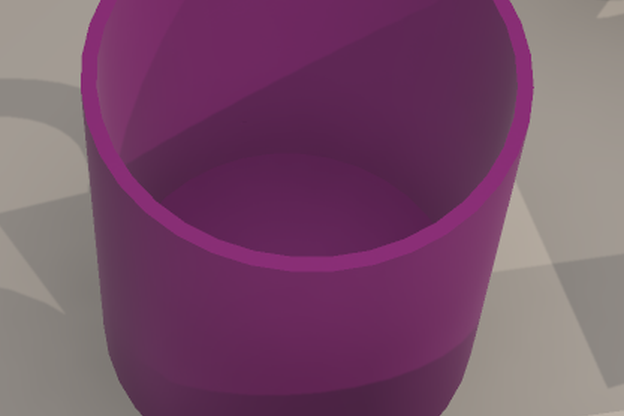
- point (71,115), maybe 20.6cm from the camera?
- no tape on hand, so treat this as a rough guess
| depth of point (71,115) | 51.1cm |
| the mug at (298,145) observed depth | 50.1cm |
